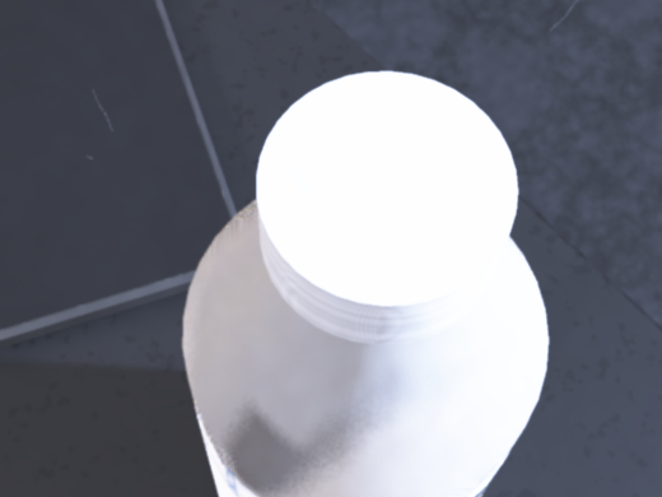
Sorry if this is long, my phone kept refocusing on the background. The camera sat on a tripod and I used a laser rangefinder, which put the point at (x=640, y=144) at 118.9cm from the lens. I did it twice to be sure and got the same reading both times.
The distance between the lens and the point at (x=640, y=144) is 118.9cm.
